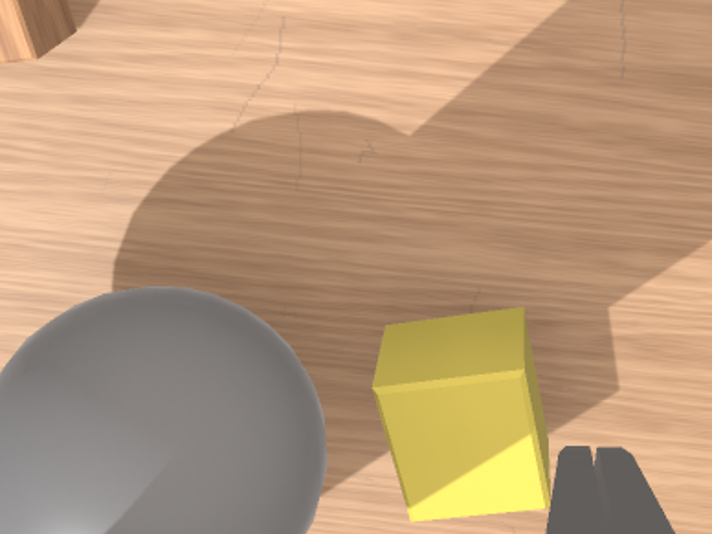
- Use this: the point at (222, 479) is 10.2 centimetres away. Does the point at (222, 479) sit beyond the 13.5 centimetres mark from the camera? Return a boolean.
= False
